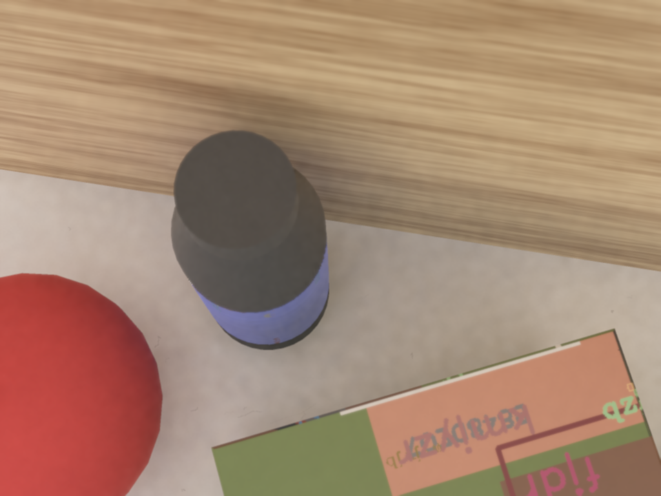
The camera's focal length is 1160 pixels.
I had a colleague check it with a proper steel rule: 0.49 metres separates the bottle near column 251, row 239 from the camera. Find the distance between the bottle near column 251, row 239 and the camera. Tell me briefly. The bottle near column 251, row 239 has a depth from the camera of 0.49 metres.
